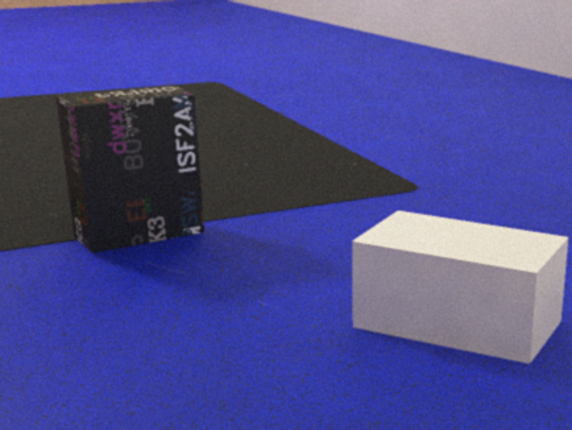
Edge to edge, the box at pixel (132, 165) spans 7 centimeters.
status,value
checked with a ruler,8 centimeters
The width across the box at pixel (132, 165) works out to 8 centimeters.
